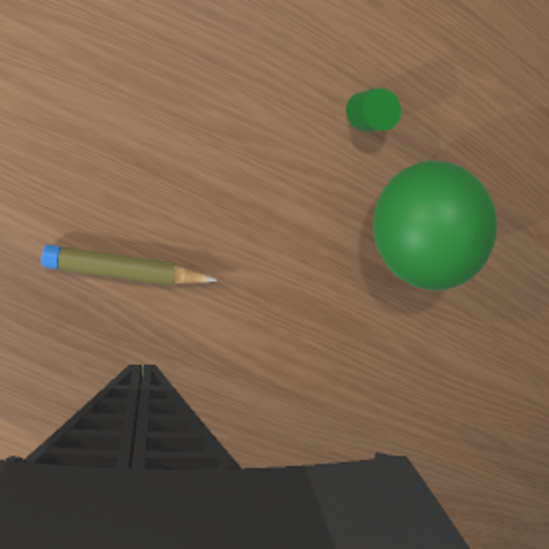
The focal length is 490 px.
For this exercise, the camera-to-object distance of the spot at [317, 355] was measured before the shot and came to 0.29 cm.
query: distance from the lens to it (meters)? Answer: 0.29 cm can't be right. It looks like about 0.293 m.
